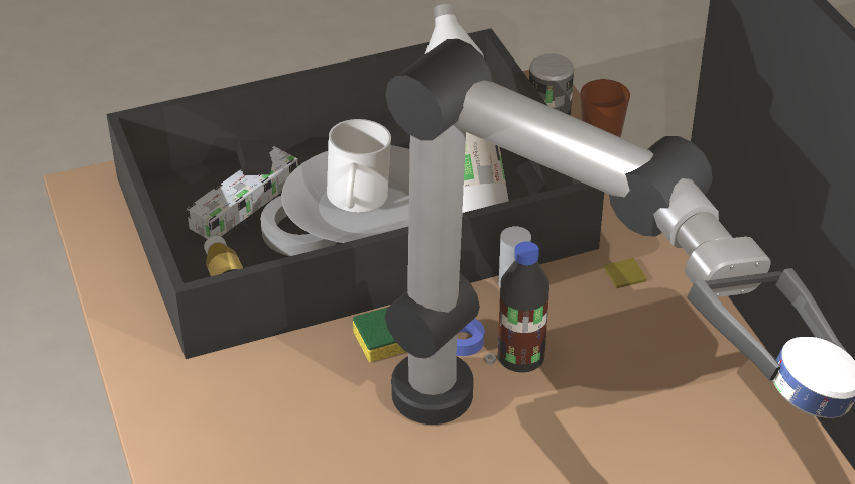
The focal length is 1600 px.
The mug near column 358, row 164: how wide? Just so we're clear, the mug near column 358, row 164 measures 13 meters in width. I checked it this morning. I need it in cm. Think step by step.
13 meters can't be right, so I'll go by the picture.
Distance from the camera ≈ 221.9 cm
Endpoints: (328, 164), (389, 166)
Apparent size = √((389 − 328)² + (166 − 164)²) = 61 px
True size = distance from the camera × apparent size ÷ focal length = 221.9 × 61 ÷ 1600 = 8.5 cm
